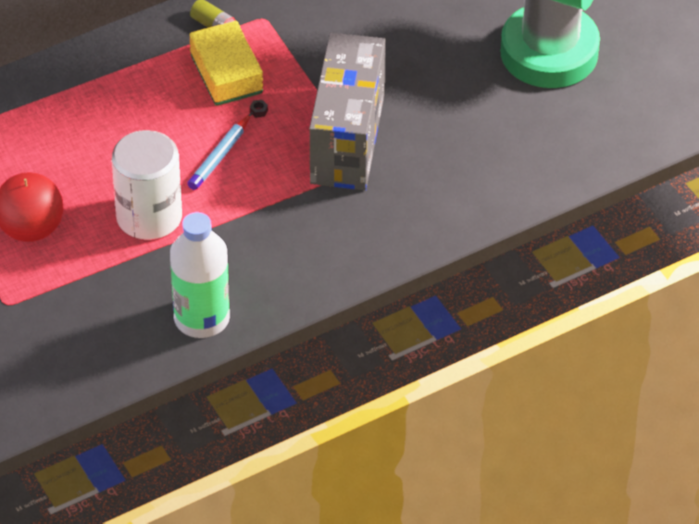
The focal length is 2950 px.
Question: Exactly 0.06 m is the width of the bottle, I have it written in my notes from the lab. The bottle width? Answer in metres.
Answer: 0.06 m

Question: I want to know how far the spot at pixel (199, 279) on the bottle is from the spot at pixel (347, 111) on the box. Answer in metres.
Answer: 0.29 m

